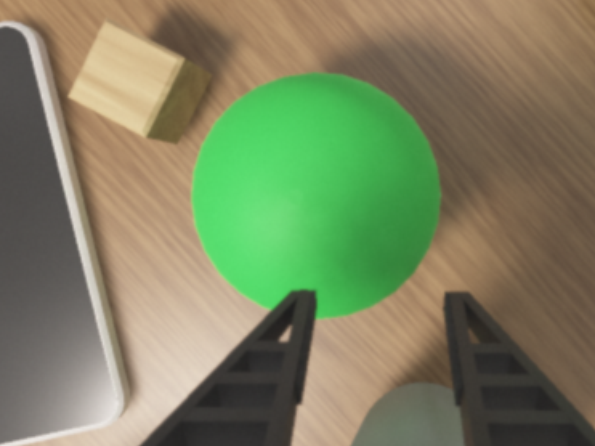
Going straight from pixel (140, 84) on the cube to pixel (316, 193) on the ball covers 9 centimeters.
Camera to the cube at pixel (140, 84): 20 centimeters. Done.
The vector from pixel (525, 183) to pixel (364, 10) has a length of 8 centimeters.
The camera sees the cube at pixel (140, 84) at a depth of 20 centimeters.
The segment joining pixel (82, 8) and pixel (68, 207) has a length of 7 centimeters.
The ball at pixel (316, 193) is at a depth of 15 centimeters.
